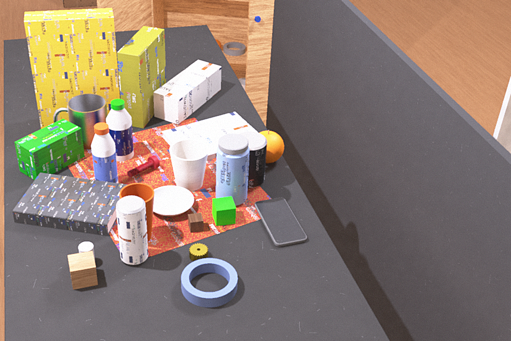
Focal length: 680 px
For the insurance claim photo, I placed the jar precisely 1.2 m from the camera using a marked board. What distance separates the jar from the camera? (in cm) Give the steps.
Distance = 120.0 cm (given)
Answer: 120.0 cm
